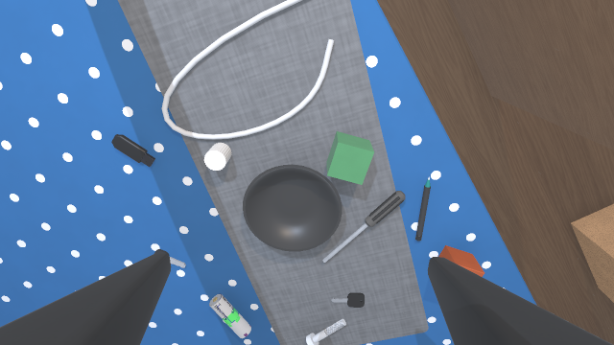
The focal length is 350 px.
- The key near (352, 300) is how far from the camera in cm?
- The key near (352, 300) sits about 47.9 centimetres away.
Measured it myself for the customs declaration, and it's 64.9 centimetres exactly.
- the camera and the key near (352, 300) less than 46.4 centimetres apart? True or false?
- false
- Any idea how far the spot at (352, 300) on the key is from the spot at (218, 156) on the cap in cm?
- 36.6 centimetres
